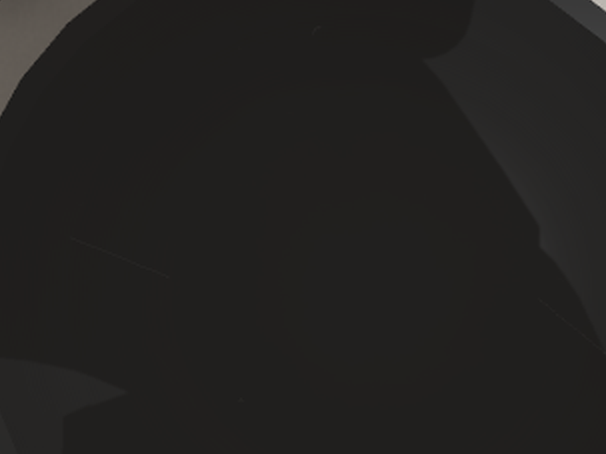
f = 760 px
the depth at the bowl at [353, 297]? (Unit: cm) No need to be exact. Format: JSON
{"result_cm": 13}

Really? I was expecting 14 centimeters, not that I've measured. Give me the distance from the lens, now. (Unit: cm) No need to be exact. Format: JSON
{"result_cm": 13}

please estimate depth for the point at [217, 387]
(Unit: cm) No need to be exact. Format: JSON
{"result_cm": 13}

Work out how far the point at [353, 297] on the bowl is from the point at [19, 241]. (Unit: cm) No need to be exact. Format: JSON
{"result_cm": 5}

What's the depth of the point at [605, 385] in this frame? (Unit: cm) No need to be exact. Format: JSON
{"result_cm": 11}

